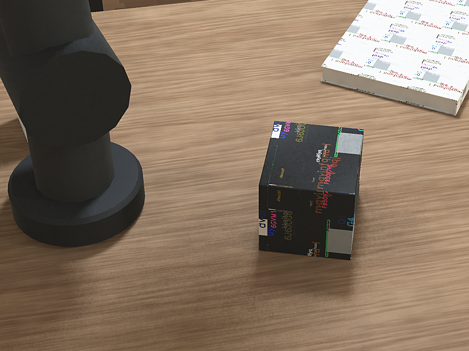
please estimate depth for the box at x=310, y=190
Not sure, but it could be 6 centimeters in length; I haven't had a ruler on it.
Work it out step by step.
Actual size ≈ 12.2 cm
Edges: (301, 254), (315, 125)
Size in the image = √((315 - 301)² + (254 - 125)²) = 130 px
Focal length ≈ 1000 px
Depth = focal length × actual size / size in the image = 1000 × 12.2 / 130 = 93.8 cm
